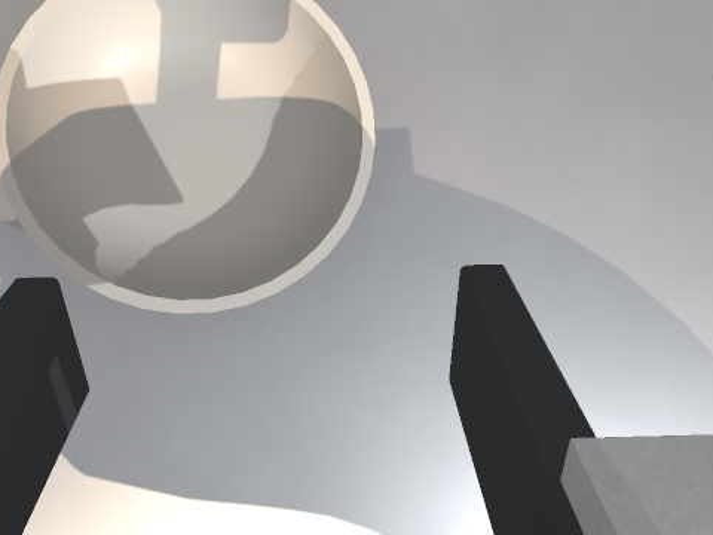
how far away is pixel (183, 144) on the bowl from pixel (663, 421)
About 15.4 cm.
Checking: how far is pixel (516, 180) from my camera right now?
17.9 cm from the camera.
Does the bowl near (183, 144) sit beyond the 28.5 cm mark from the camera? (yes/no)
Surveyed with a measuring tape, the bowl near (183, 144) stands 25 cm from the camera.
No
